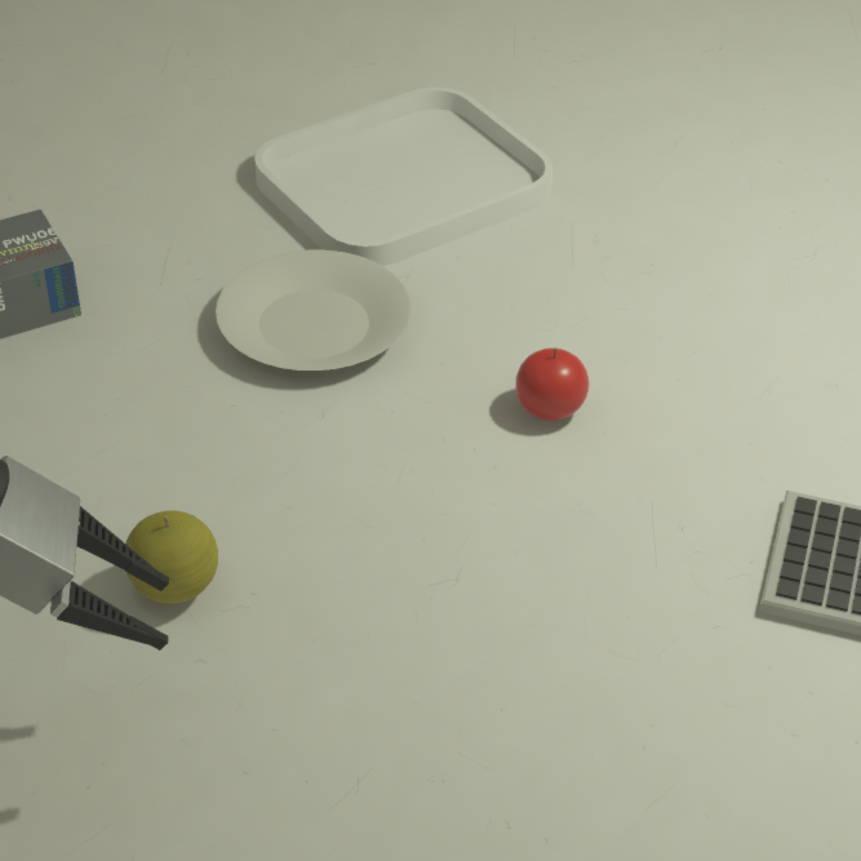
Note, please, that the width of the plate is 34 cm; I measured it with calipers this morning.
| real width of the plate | 34 cm. |
